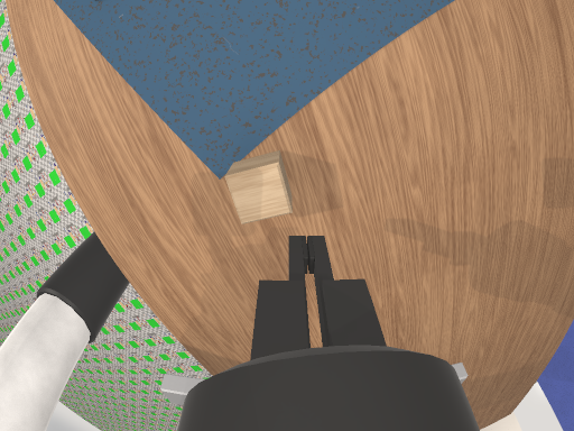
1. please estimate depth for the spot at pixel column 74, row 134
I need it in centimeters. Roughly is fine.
about 16 cm
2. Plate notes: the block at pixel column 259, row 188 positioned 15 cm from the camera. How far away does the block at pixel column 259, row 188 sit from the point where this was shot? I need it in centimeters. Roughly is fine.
15 cm
